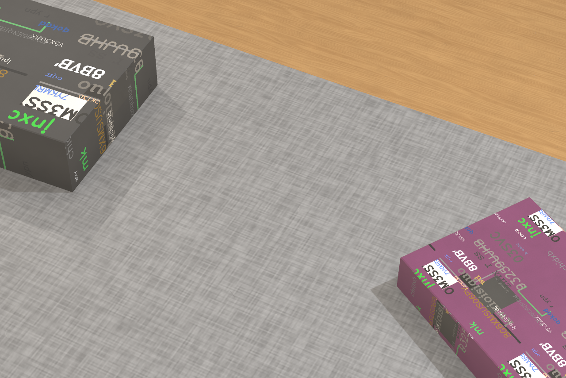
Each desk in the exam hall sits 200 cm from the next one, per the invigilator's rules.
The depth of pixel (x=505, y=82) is 233.6 cm.
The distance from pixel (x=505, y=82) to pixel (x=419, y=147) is 134.1 cm.
